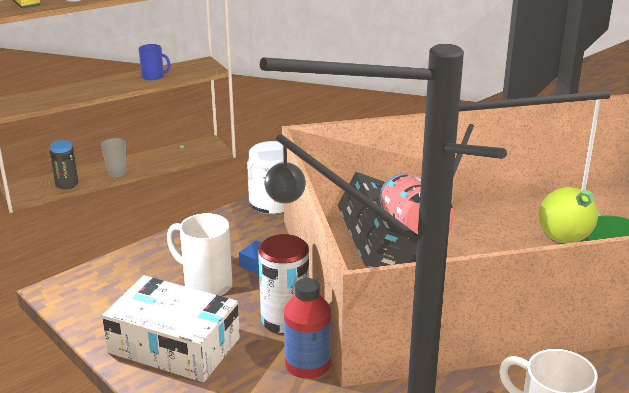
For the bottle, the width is 0.057 m.
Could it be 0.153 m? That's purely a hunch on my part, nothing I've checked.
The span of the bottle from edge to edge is 0.057 m.
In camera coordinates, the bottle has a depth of 1.114 m.
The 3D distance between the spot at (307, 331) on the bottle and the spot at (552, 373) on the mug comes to 0.296 m.
